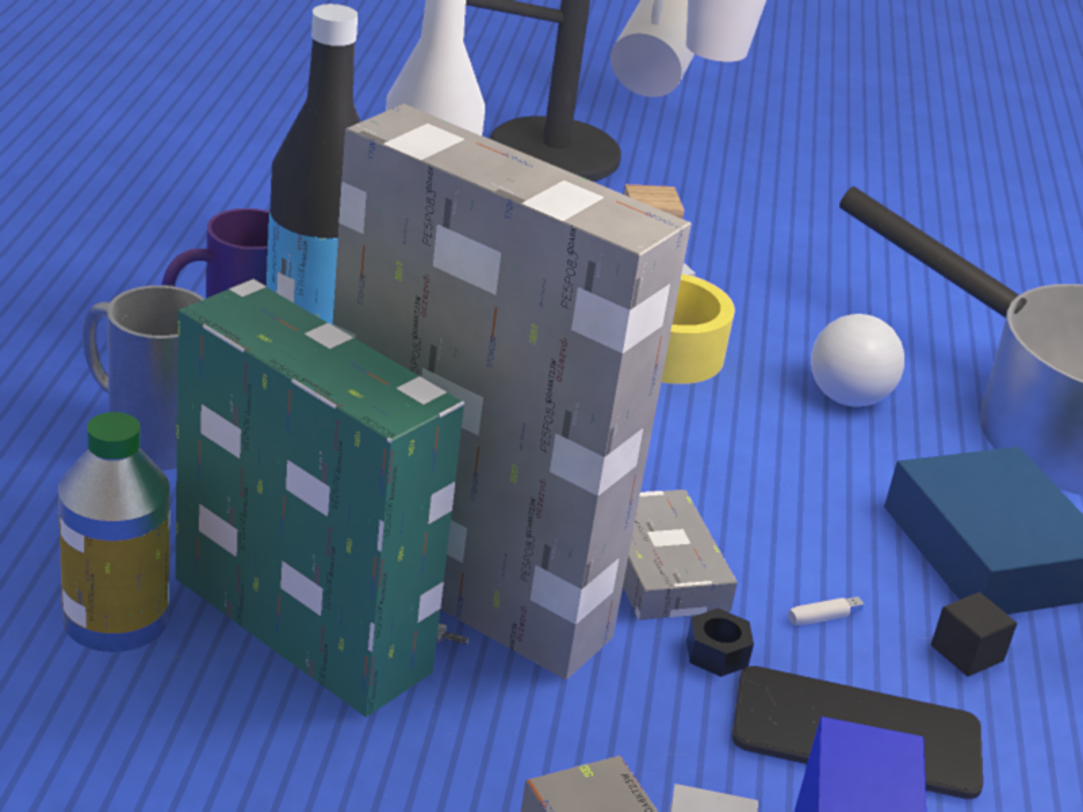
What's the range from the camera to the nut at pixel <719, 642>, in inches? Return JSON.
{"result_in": 45.6}

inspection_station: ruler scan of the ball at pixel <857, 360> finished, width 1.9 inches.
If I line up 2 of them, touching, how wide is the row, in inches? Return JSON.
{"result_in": 3.8}

